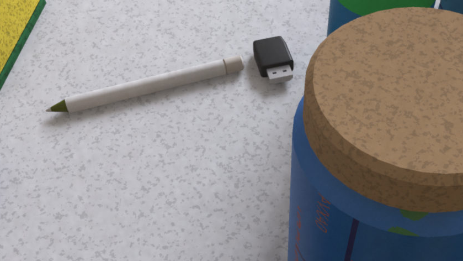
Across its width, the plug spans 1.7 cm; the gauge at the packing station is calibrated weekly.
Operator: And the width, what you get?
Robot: 1.7 cm wide.
